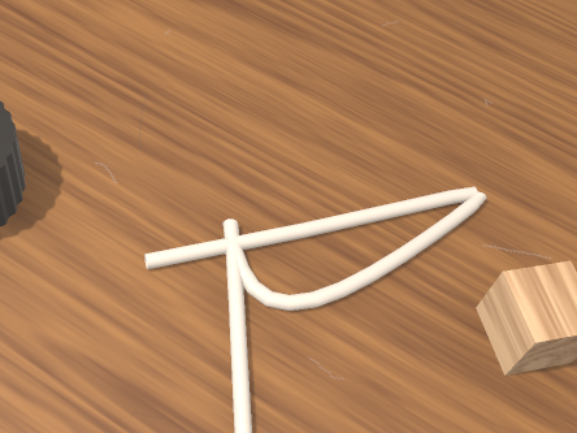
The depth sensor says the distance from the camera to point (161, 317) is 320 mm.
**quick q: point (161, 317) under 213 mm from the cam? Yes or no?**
No

